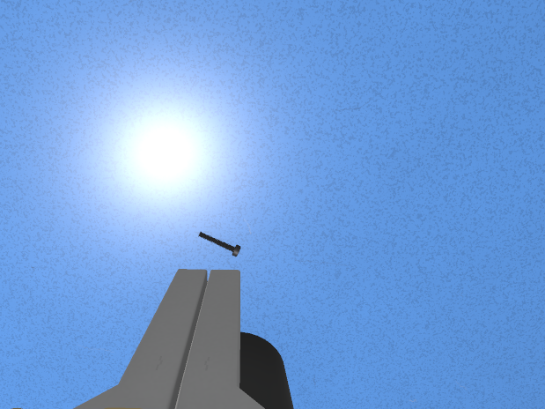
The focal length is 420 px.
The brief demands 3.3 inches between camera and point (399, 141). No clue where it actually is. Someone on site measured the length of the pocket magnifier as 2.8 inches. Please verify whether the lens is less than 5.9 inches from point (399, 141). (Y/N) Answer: N.
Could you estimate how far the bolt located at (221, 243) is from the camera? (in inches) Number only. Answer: 8.1
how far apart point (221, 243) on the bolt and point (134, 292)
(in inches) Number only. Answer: 2.2
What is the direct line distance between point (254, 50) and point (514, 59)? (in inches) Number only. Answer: 4.4
